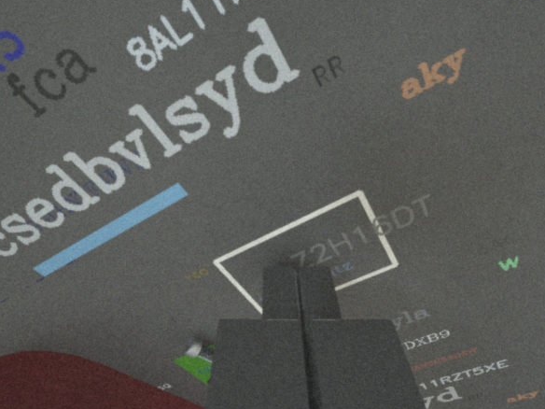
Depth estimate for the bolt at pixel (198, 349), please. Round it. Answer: 13 centimeters
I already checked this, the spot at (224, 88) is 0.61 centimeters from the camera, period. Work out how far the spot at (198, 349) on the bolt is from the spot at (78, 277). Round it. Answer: 5 centimeters
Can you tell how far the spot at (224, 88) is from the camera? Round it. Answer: That 0.61 centimeters doesn't fit this picture. I'd estimate 8 centimeters.
